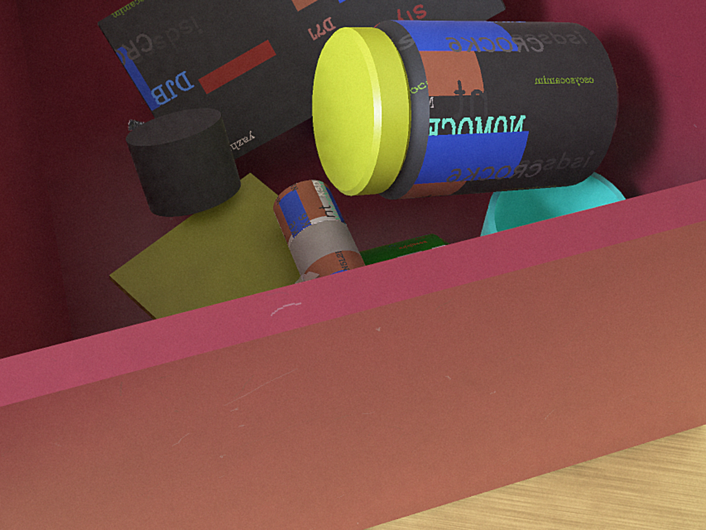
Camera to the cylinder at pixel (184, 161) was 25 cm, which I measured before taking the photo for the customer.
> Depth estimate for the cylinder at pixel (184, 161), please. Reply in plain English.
The depth is 25 cm.
